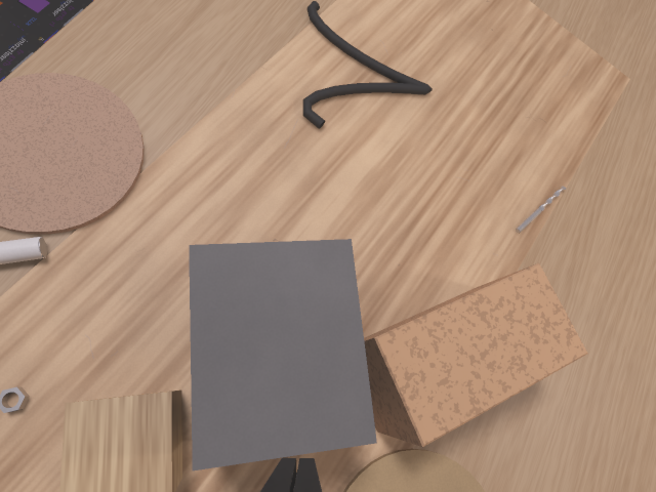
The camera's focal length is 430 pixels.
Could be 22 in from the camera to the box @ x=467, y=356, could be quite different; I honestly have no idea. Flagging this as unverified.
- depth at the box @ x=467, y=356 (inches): 7
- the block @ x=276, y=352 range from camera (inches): 6
